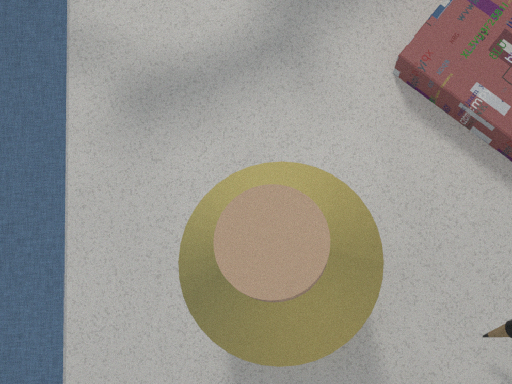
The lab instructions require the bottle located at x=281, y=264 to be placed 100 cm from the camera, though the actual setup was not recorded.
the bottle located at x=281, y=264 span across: 7 cm
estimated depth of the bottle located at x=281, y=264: 19 cm
